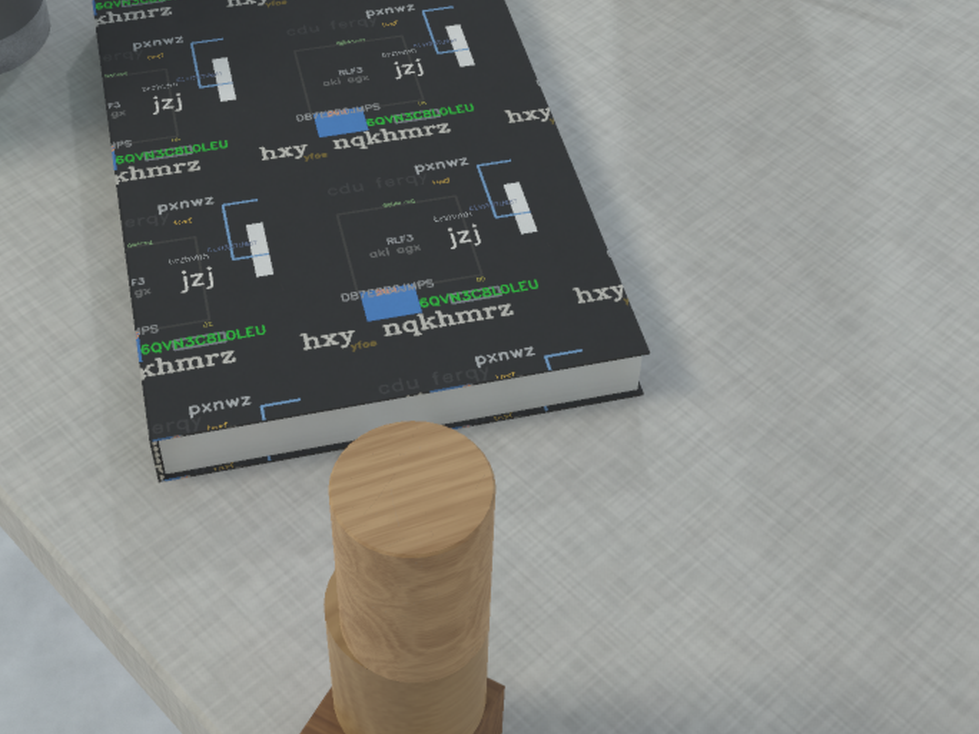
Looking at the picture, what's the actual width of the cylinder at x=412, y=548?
1.2 inches
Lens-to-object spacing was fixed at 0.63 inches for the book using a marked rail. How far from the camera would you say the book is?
0.63 inches can't be right. It looks like about 20.6 inches.
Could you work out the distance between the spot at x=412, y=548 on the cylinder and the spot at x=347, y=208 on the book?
Close to 9.2 inches.
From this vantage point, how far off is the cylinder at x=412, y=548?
Maybe 12.1 inches.
